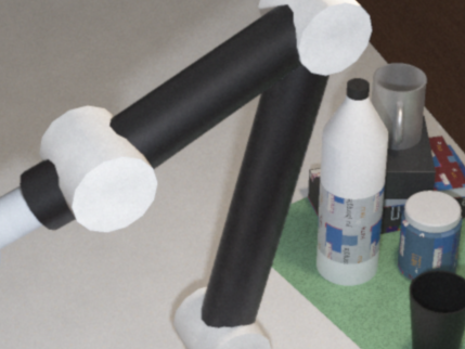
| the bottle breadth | 0.09 metres |
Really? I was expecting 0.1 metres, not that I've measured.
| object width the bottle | 0.09 metres |
